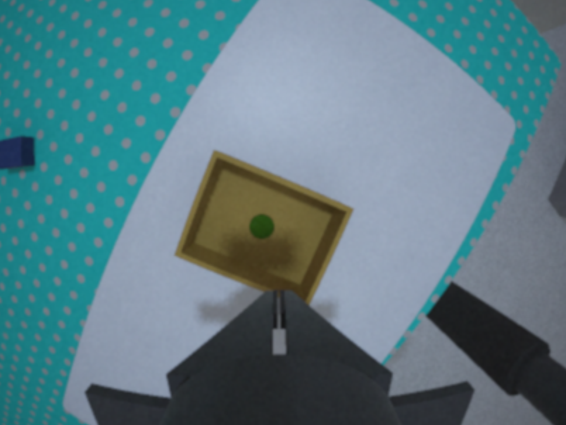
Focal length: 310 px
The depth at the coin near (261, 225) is 258 mm.
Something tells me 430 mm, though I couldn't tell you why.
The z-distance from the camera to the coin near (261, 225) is 258 mm.
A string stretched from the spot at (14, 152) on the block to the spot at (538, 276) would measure 1676 mm.
